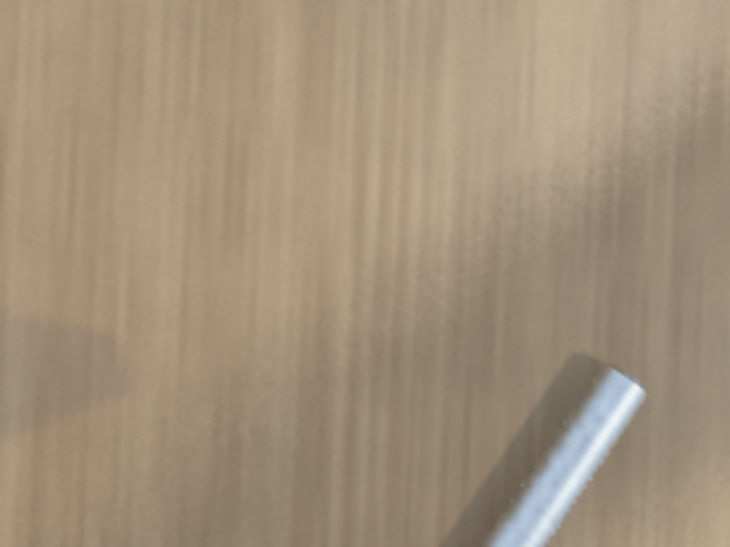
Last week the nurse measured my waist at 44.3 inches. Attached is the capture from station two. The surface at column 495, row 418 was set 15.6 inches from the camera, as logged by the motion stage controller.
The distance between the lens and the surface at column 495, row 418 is 15.6 inches.
